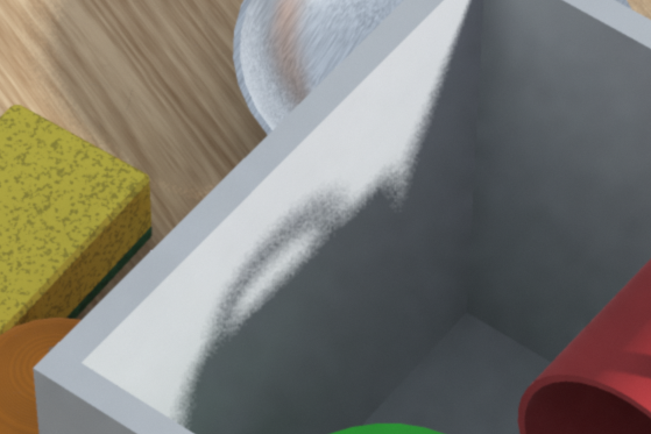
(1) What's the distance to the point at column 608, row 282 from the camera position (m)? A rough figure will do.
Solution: That's 1.5 m.
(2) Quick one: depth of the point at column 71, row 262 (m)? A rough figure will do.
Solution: The camera is 1.6 m from the point at column 71, row 262.
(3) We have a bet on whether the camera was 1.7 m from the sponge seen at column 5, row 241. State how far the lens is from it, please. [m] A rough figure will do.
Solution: Around 1.6 m.
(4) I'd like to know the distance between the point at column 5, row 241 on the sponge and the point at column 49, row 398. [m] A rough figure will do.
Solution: That's roughly 0.3 m.
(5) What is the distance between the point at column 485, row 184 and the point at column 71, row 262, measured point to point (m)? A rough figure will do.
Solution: The distance is about 0.2 m.
